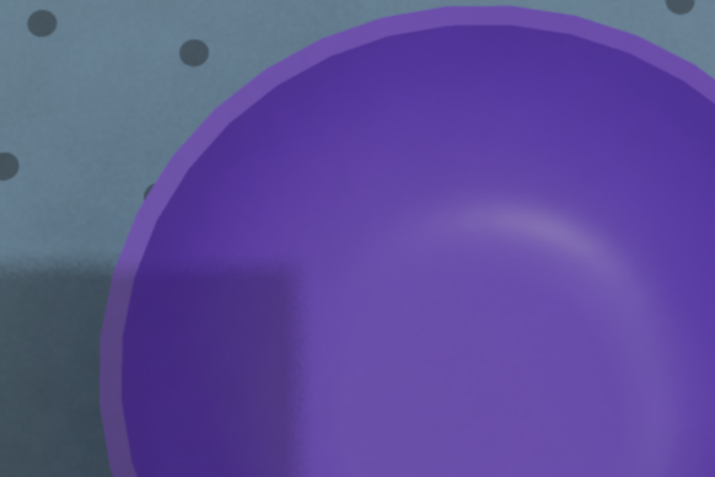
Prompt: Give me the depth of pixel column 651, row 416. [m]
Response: 0.36 metres

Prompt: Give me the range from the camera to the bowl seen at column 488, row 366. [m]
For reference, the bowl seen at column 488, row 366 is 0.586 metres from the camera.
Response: 0.586 metres

